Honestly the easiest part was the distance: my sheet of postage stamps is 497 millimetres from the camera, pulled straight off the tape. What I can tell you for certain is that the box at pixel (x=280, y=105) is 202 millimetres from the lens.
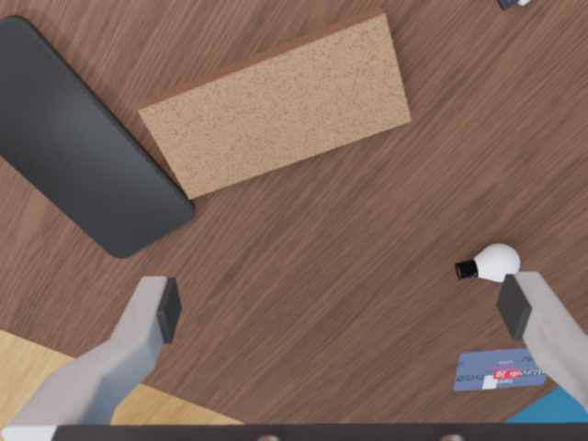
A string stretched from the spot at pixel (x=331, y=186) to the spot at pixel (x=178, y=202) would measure 77 millimetres.
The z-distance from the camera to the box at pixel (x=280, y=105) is 202 millimetres.
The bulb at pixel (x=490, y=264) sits 255 millimetres from the camera.
